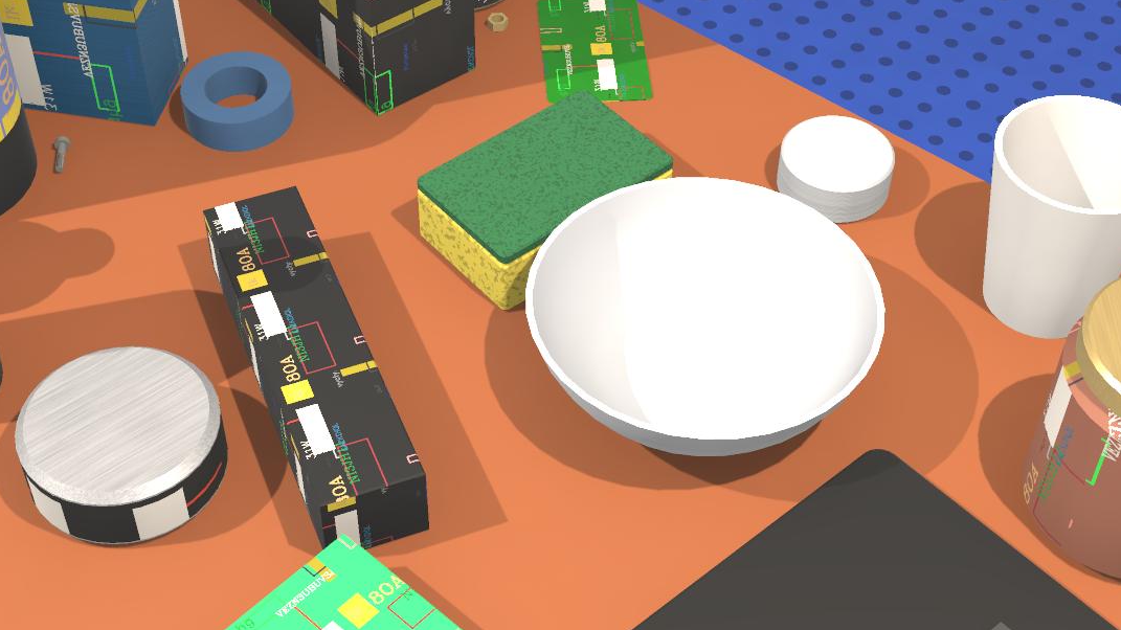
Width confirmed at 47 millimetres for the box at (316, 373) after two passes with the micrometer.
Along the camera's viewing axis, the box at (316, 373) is 735 millimetres out.
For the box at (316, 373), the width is 47 millimetres.
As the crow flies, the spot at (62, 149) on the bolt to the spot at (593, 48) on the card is 269 millimetres.
